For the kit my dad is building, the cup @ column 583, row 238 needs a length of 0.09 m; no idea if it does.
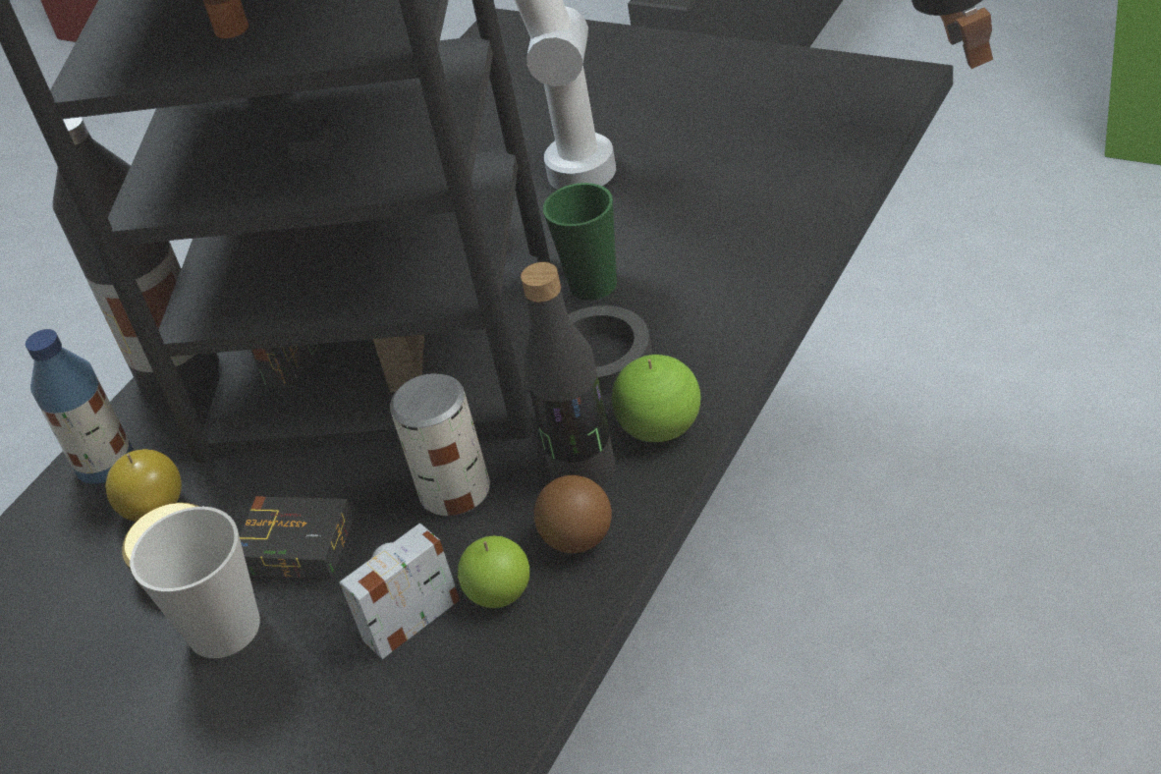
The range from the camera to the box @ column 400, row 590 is 1.27 m.
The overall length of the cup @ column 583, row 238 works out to 0.12 m.
